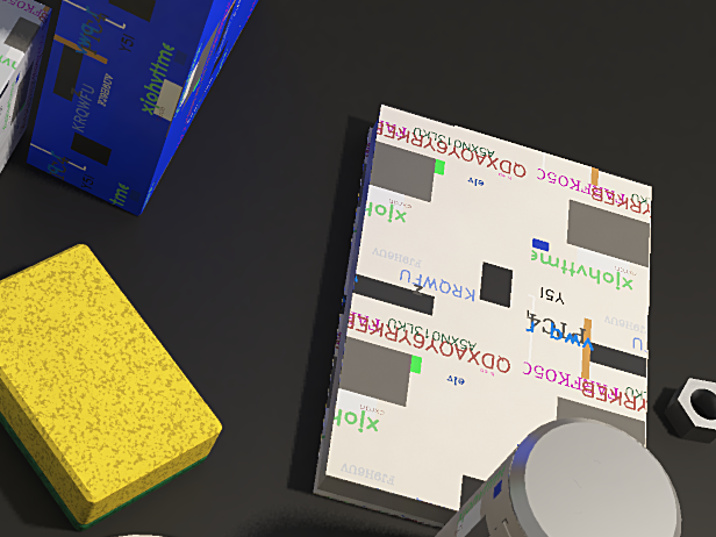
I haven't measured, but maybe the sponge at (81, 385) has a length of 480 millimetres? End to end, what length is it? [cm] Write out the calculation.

Distance from the camera: about 62.3 cm
Opposite edges: (8, 277), (156, 488)
Size in the image = sqrt((156 - 8)^2 + (488 - 277)^2) = 258 px
Focal length: about 1510 px
Physical size = distance from the camera * size in the image / focal length = 62.3 * 258 / 1510 = 10.6 cm
